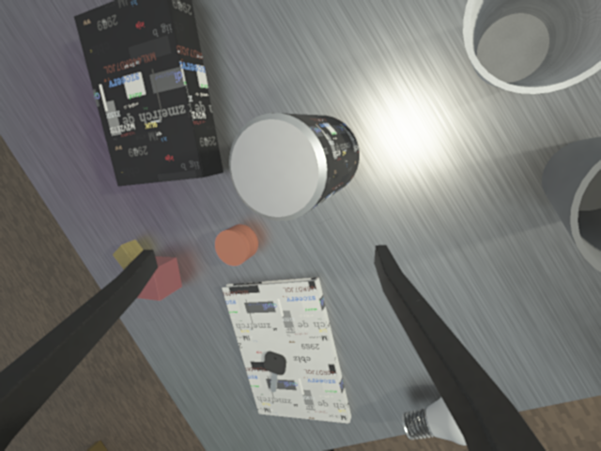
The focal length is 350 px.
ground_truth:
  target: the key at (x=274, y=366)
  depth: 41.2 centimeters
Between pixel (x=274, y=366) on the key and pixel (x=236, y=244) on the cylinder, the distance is 15.8 centimeters.
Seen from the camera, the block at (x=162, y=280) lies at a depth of 41.8 centimeters.
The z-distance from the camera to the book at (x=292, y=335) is 39.4 centimeters.
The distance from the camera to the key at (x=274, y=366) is 41.2 centimeters.
